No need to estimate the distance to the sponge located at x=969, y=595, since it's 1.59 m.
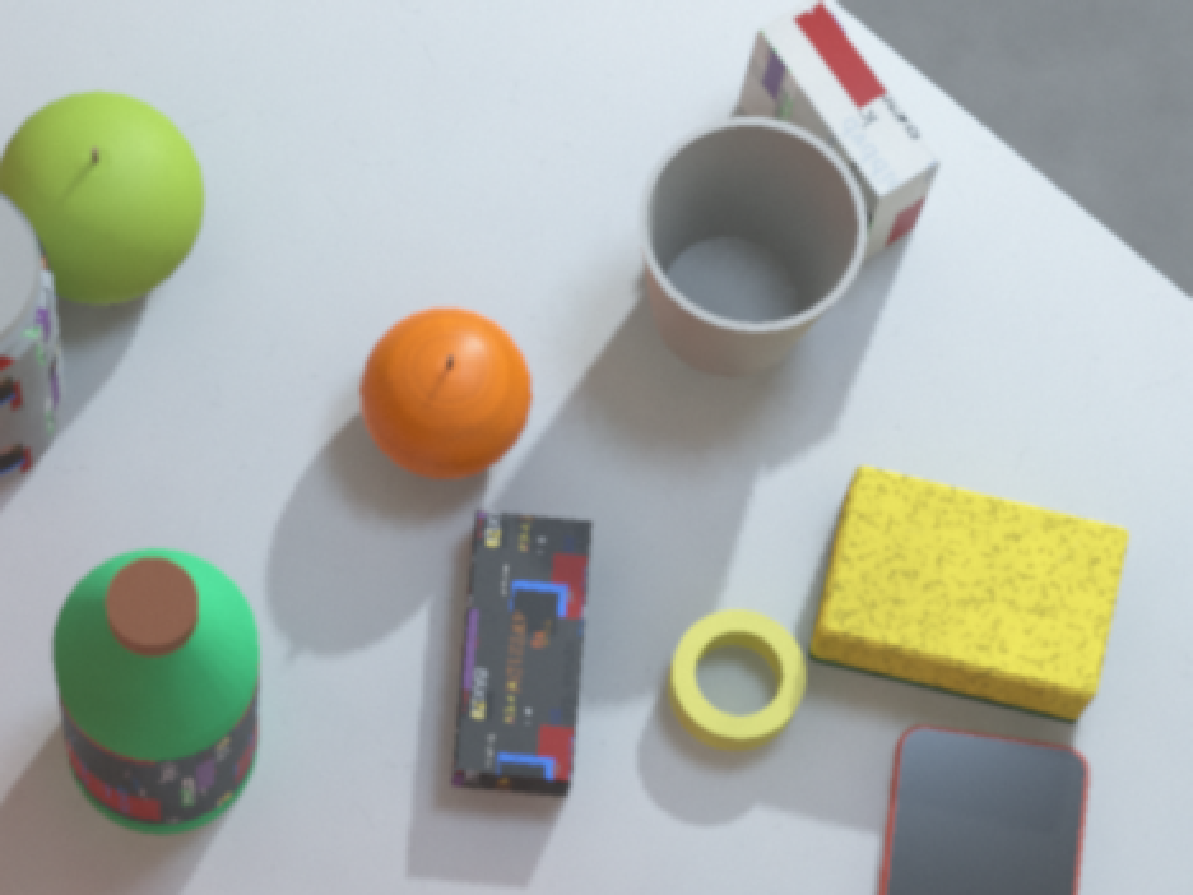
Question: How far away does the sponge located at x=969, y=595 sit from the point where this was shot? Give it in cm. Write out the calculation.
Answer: Distance = 159.0 cm (given)
So the depth is 159.0 cm.
